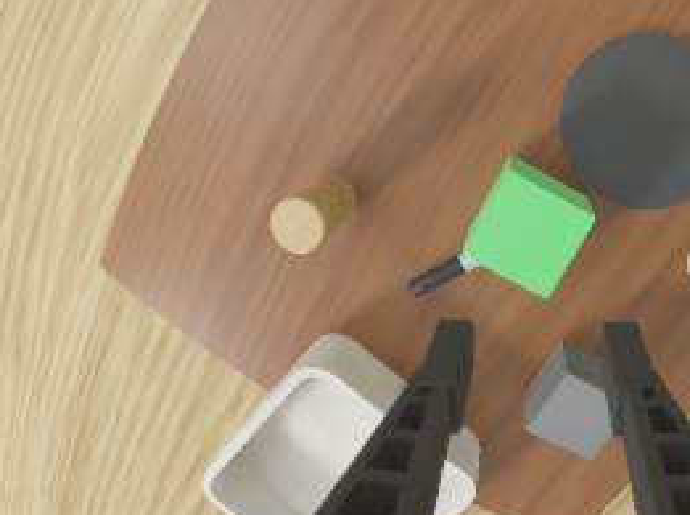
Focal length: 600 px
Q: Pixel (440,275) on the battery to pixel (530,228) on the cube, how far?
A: 7.1 cm
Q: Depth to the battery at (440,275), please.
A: 32.3 cm
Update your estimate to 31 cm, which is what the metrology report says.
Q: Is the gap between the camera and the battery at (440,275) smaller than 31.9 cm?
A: Yes
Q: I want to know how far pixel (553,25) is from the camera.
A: 26.3 cm
